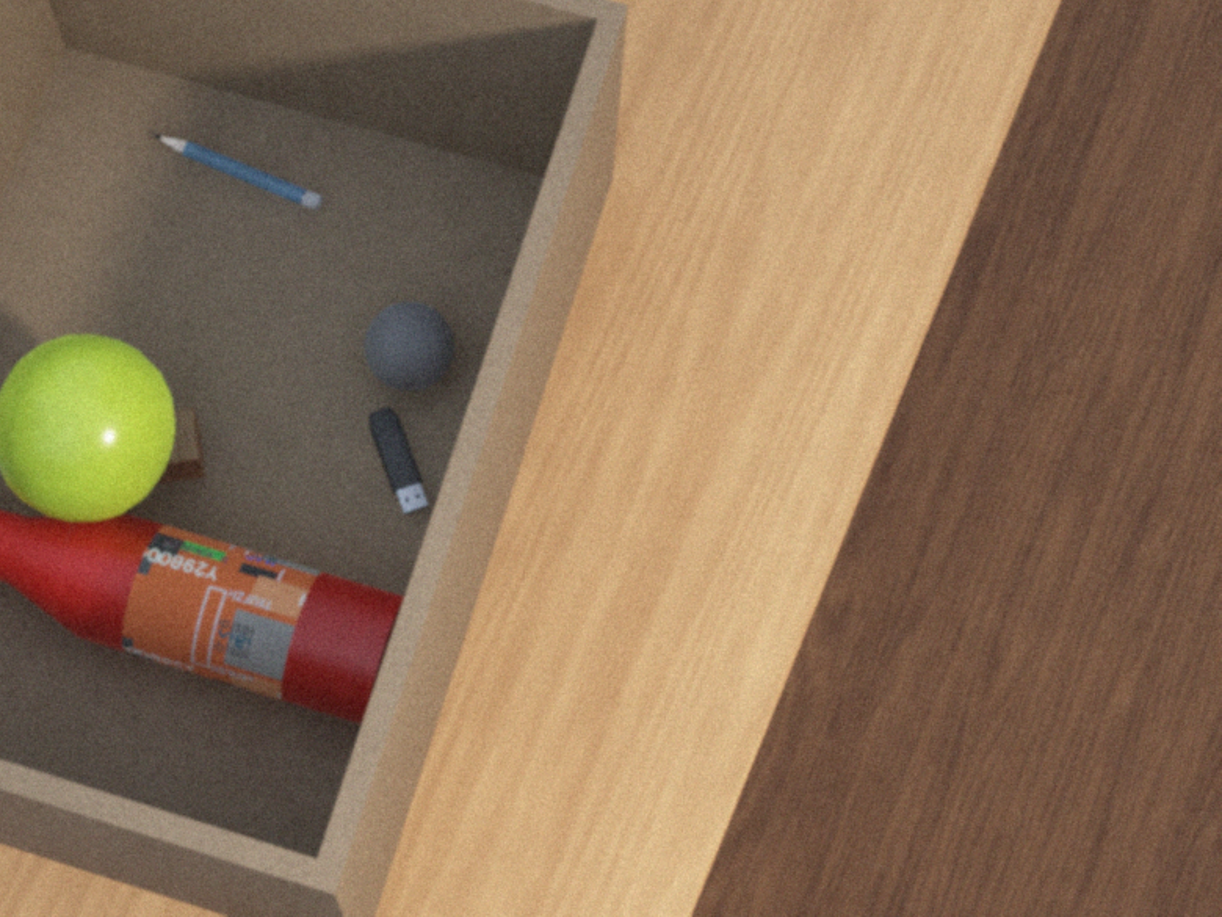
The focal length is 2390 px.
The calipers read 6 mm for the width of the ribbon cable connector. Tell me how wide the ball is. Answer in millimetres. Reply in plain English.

For the ball, the width is 41 mm.

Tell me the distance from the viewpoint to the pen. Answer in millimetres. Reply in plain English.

Along the camera's viewing axis, the pen is 1187 mm out.

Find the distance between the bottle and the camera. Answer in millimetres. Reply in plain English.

The camera is separated from the bottle by 1051 mm.

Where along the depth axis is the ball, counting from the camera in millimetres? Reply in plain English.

The ball is at a depth of 1114 mm.

